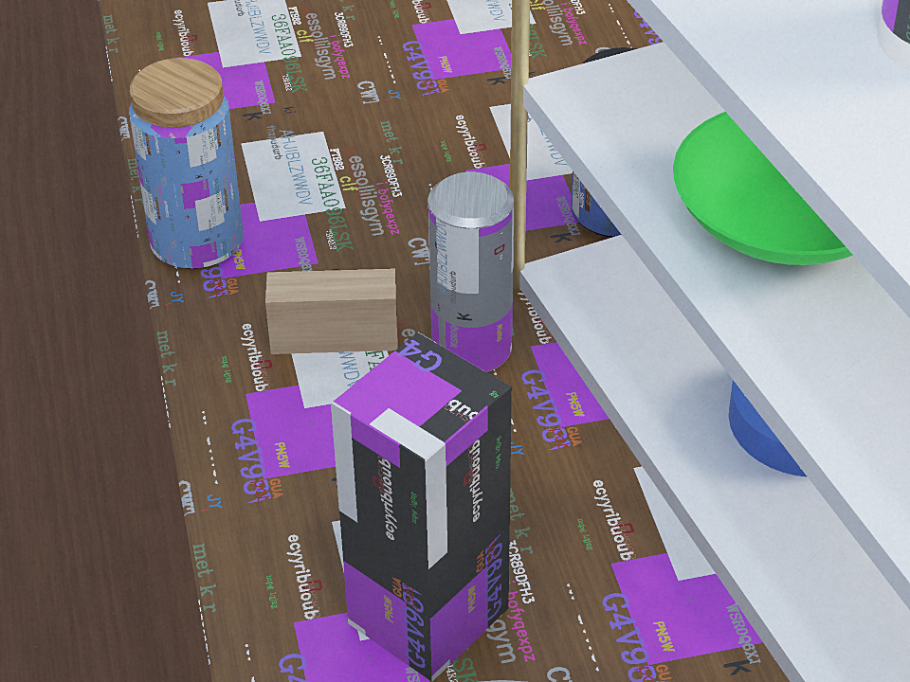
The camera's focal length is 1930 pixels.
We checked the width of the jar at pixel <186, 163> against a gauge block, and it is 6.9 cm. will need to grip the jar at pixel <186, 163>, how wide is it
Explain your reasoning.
True size ≈ 6.9 cm (from the question)
There's nothing to calculate: the width is 6.9 cm.
